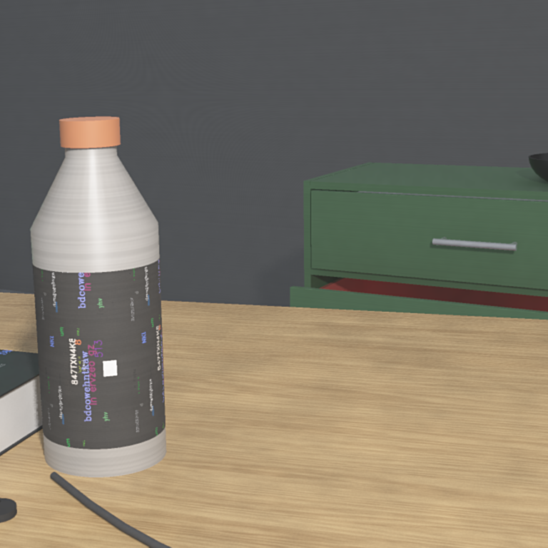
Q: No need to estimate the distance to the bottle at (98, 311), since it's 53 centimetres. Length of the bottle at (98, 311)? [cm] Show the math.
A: Depth = 53.0 cm (given)
Edge pixels: (89, 117), (105, 477)
Size in pixels = √((105 − 89)² + (477 − 117)²) = 360 px
Focal length ≈ 1060 px
Physical size = depth × size in pixels / focal length = 53.0 × 360 / 1060 = 18.0 cm
